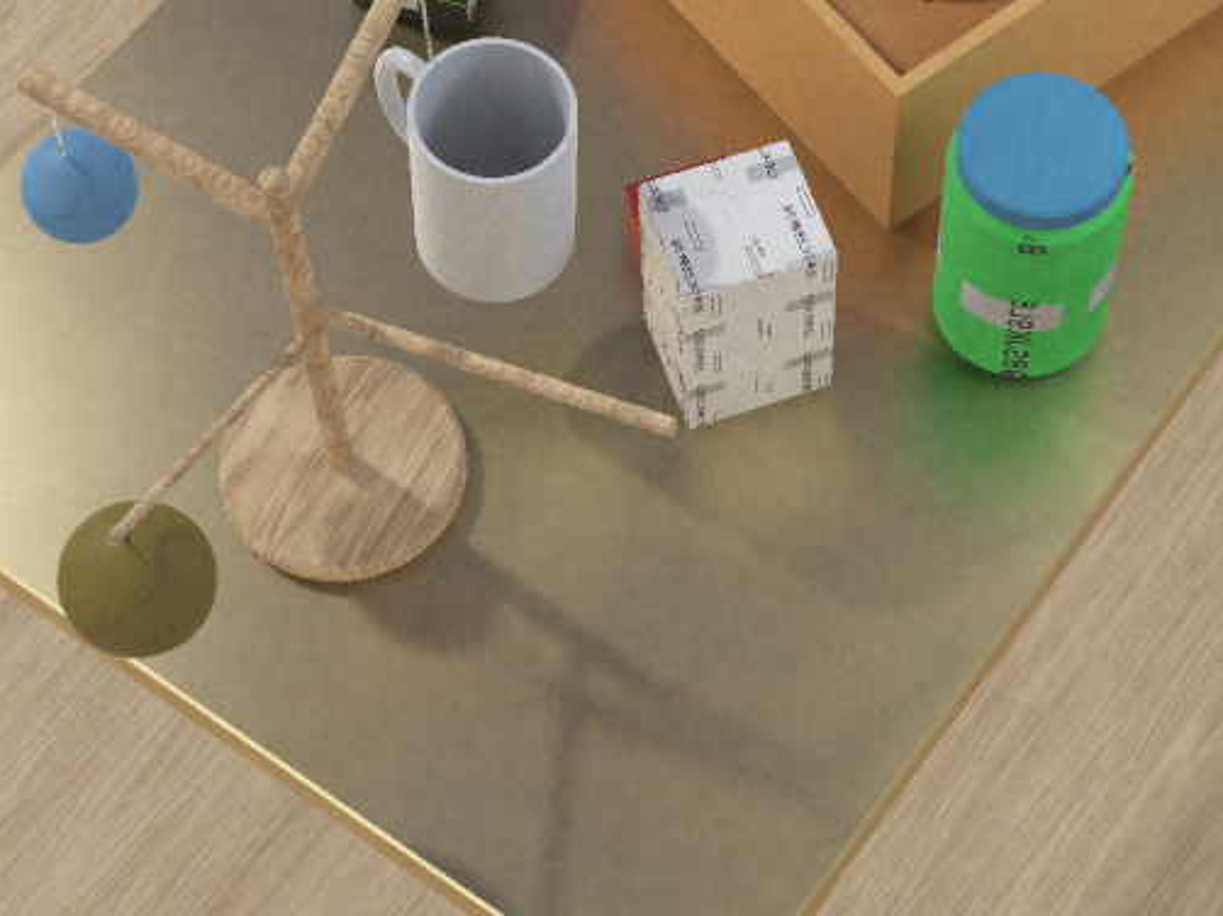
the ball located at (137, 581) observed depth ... 4.3 ft
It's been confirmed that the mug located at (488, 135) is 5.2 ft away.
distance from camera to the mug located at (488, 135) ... 5.2 ft
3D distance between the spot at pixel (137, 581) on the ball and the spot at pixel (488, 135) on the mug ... 1 ft
